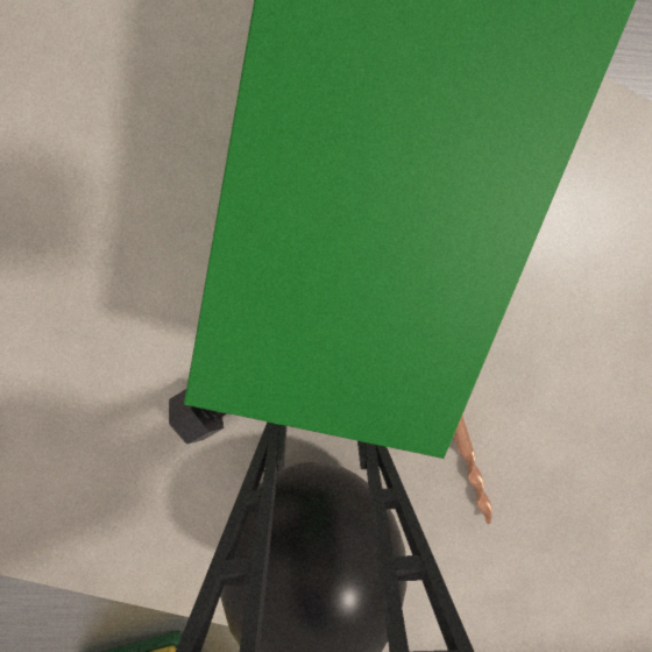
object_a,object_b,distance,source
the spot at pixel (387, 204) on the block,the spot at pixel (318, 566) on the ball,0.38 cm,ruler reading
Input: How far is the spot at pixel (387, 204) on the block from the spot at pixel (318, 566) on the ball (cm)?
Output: It looks closer to 10 cm, so I'd double-check that 0.38 cm.
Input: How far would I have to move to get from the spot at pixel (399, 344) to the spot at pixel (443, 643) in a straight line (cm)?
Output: 22 cm
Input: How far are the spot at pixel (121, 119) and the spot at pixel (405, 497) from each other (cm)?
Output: 14 cm
